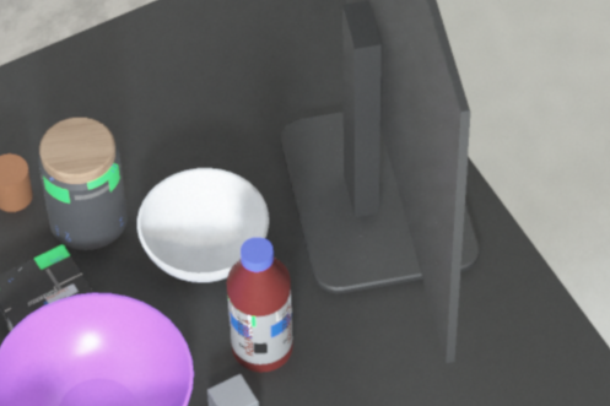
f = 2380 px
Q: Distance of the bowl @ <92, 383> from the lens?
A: 7.6 feet.
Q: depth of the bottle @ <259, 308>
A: 7.3 feet.
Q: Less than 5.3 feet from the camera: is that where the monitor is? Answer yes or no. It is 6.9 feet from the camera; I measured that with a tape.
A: No.
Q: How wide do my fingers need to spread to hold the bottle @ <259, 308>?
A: 0.2 feet.
